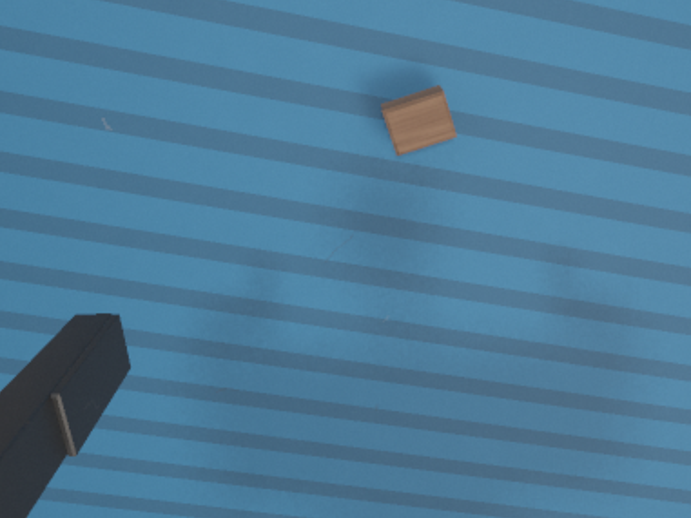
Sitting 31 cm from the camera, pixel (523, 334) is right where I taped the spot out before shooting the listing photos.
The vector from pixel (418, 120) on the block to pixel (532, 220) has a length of 8.1 cm.
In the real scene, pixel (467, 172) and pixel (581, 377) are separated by 13.5 cm, point to point.
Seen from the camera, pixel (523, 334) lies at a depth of 31 cm.
